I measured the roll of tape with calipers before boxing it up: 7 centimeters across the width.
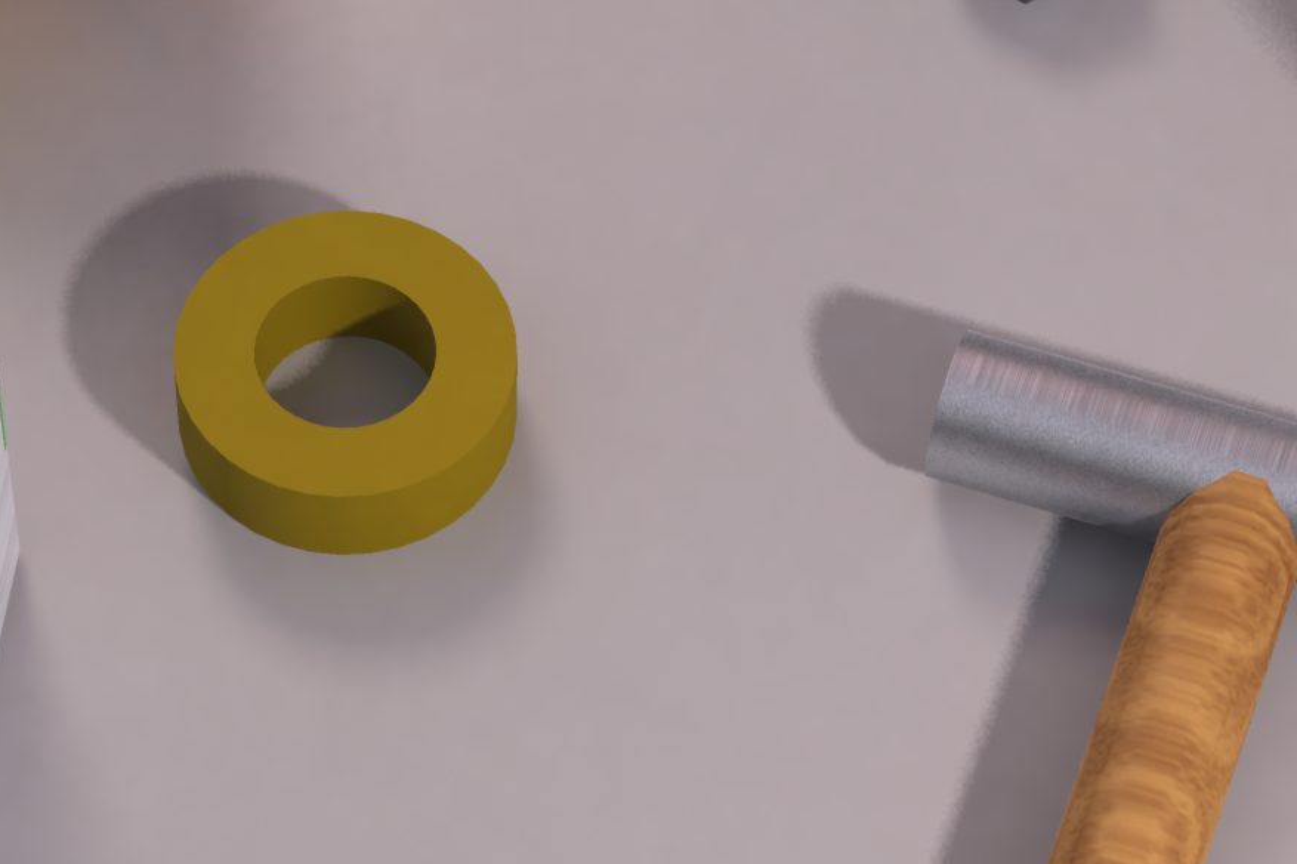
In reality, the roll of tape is 7 centimeters wide.
